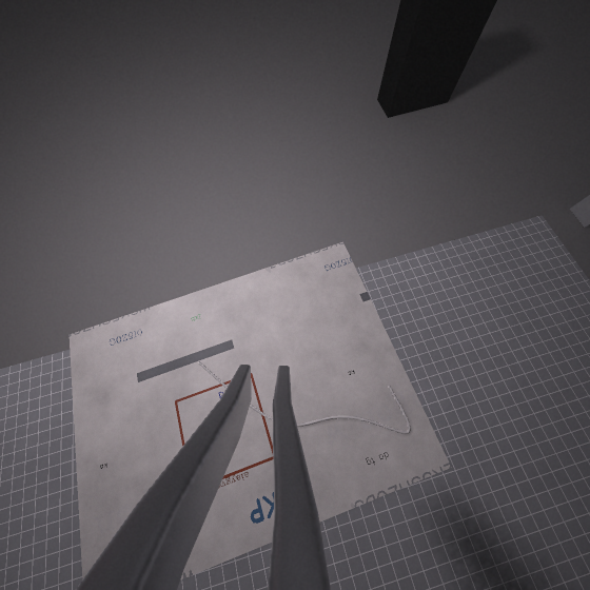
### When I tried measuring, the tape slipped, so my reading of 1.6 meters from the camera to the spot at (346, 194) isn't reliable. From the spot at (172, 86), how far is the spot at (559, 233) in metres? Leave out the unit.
2.143

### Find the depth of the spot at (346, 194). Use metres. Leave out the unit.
1.263

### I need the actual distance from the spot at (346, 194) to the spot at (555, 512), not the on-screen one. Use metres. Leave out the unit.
1.198

